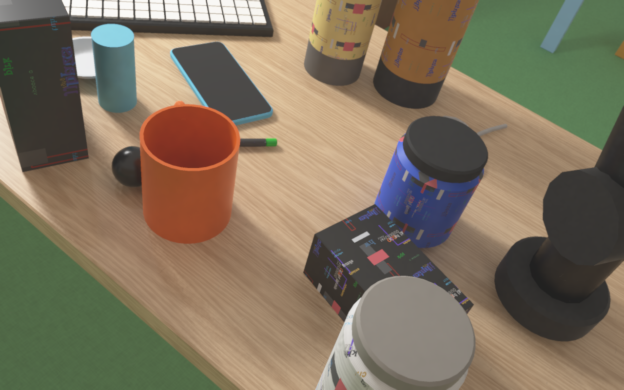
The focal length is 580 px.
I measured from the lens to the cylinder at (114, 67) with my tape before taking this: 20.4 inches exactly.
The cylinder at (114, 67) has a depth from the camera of 20.4 inches.
